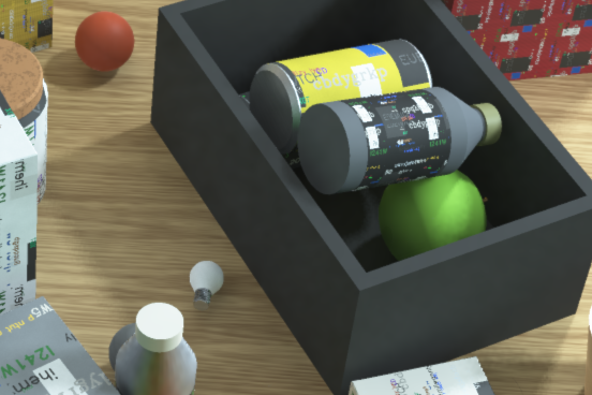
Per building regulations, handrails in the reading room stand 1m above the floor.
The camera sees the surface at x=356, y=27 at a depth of 1.65m.
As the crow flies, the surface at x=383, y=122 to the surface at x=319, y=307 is 0.13m.
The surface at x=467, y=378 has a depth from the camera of 1.44m.
